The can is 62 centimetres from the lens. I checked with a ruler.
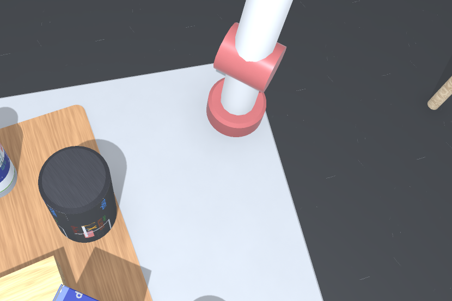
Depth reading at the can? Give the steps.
Depth ≈ 62.0 cm (given)
So the depth is 62.0 cm.
